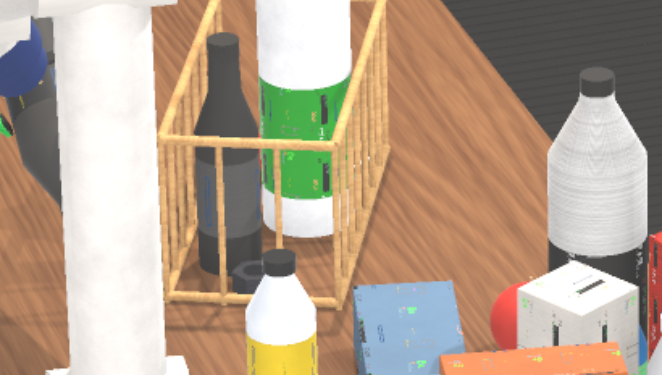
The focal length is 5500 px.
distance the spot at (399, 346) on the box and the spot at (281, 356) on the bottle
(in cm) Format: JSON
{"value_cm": 13}

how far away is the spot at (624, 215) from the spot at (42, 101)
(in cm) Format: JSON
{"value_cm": 54}

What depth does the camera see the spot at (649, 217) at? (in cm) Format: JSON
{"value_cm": 690}

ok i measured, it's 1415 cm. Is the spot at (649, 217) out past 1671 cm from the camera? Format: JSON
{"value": false}

